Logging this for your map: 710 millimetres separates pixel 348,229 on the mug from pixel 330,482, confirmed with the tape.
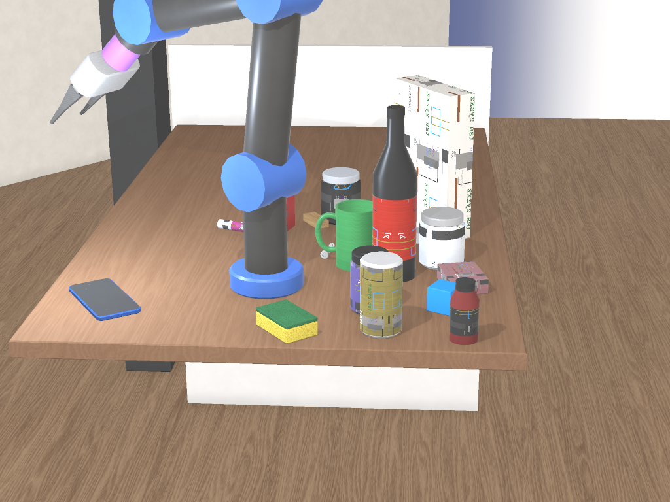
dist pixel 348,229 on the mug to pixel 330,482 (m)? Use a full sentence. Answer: The distance from pixel 348,229 on the mug to pixel 330,482 is 0.71 meters.
